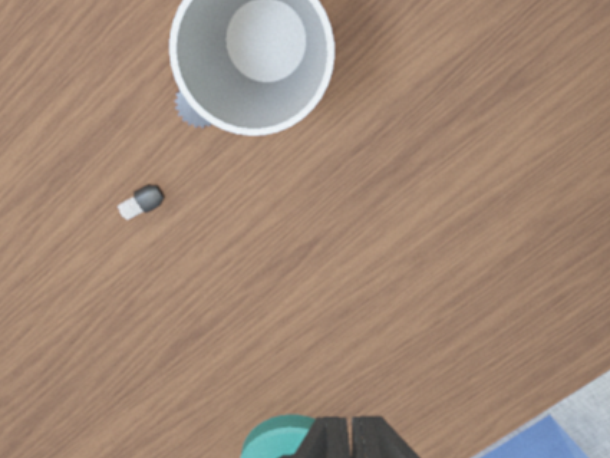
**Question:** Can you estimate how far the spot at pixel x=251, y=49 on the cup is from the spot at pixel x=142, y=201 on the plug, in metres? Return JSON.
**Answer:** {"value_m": 0.13}

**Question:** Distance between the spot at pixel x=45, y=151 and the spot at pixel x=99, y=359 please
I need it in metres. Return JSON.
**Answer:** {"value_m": 0.173}

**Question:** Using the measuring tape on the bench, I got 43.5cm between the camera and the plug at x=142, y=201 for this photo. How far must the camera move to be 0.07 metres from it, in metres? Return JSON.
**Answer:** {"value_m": 0.365}

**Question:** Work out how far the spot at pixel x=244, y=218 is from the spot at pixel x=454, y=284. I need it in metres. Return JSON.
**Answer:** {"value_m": 0.165}

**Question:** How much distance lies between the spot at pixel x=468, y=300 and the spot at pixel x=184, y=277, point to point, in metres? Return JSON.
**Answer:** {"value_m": 0.218}

